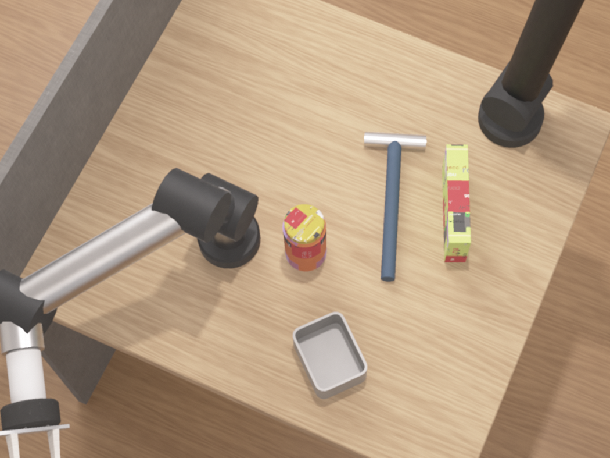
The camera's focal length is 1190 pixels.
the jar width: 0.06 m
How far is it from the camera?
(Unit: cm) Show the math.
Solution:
Real size ~ 6.0 cm, as given
Edges: (283, 238), (326, 238)
Apparent size = 326 - 283 = 43 px
Distance from the camera = focal length * real size / apparent size = 1190 * 6.0 / 43 = 166.0 cm
